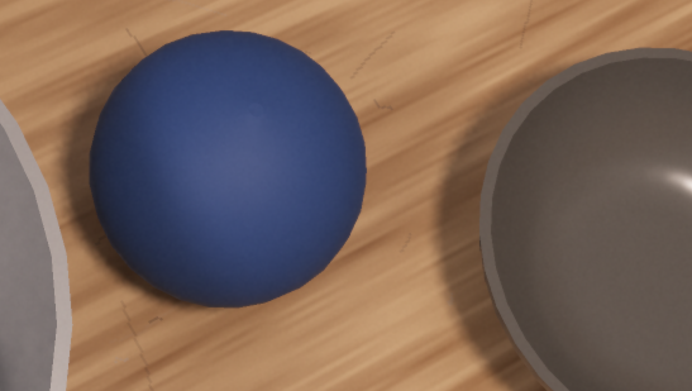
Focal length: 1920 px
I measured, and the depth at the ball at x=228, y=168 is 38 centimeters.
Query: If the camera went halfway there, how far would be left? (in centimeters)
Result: Going by the figure you gave, it's 19 centimeters.
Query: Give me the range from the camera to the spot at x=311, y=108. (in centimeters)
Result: 39 centimeters from the camera.
